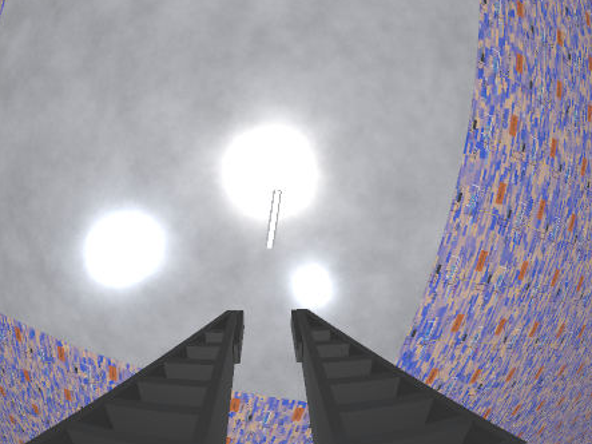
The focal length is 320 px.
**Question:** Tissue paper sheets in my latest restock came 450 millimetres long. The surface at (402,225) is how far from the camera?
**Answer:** About 368 millimetres from the camera.

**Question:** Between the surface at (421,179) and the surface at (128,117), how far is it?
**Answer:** Roughly 348 millimetres.

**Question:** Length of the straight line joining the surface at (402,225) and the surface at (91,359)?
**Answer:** I'd say 1416 millimetres.

